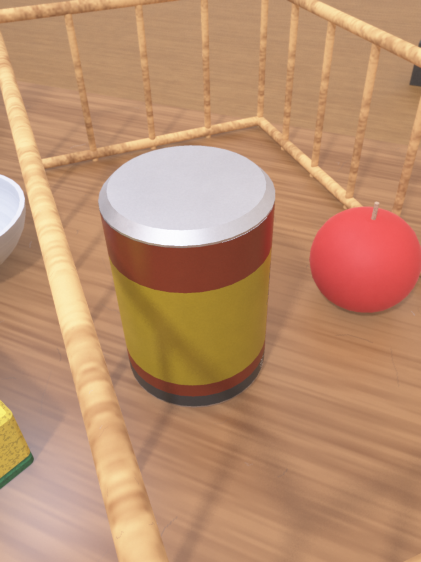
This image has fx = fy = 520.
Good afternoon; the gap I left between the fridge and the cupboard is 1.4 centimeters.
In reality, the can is 7 centimeters wide.
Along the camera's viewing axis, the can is 20 centimeters out.
